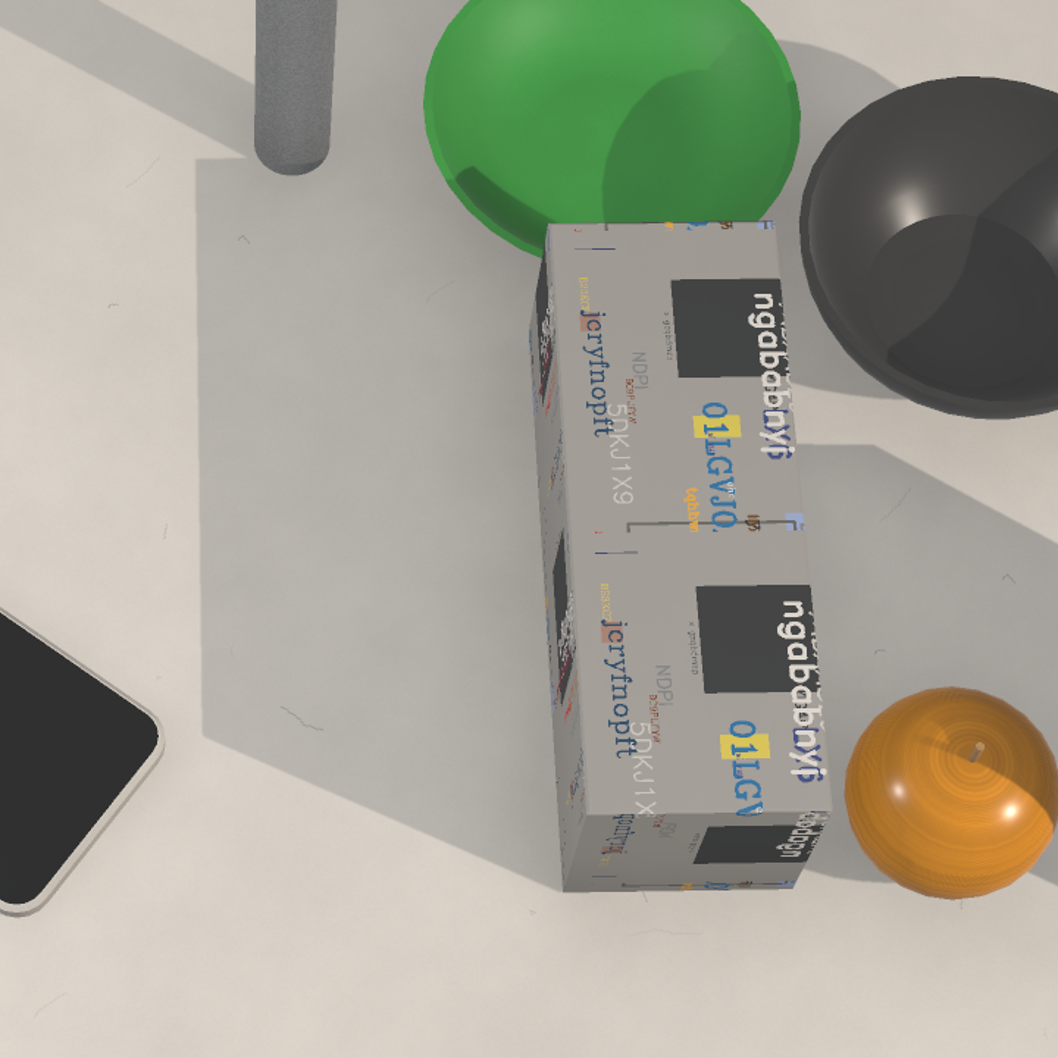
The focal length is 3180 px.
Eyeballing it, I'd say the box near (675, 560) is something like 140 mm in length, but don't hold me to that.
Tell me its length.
Roughly 201 mm.
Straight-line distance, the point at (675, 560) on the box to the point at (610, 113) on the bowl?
Roughly 204 mm in a straight line.
